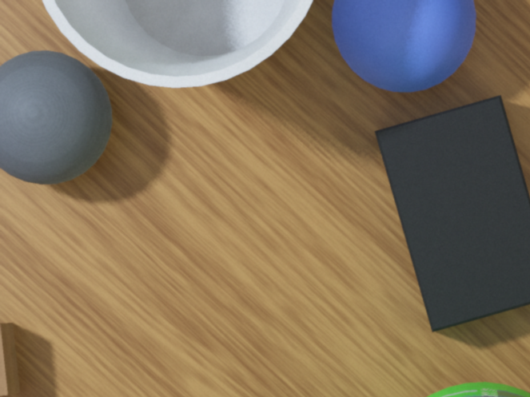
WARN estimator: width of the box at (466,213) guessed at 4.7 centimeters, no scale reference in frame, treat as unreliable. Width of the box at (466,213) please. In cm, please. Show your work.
Distance ≈ 80.1 cm
Edges: (404, 231), (529, 195)
Size in pixels = √((529 - 404)² + (231 - 195)²) = 130 px
Focal length ≈ 2690 px
True size = distance × size in pixels / focal length = 80.1 × 130 / 2690 = 3.9 cm
